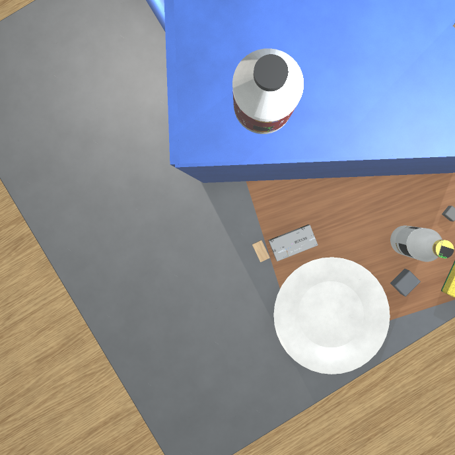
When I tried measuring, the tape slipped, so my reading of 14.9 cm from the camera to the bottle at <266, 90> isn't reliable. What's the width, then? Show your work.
Distance from the camera ~ 54.9 cm
Endpoints: (232, 91), (302, 91)
Apparent size = 302 - 232 = 70 px
Focal length ~ 580 px
True size = distance from the camera * apparent size / focal length = 54.9 * 70 / 580 = 6.6 cm
